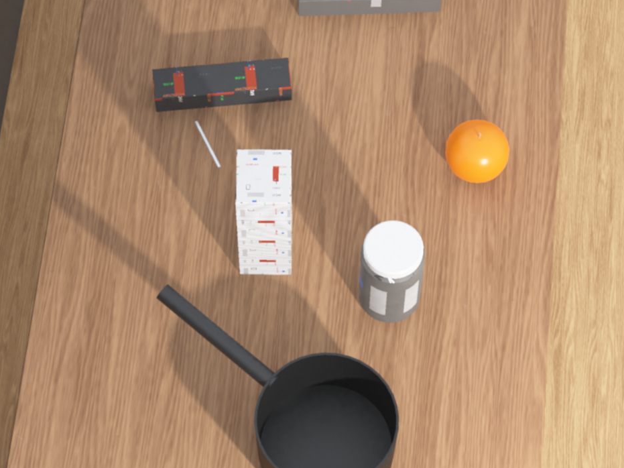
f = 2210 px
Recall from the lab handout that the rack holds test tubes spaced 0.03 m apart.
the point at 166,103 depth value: 2.86 m.
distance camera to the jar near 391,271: 2.62 m.
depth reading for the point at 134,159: 2.84 m.
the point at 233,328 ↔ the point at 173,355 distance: 0.08 m.
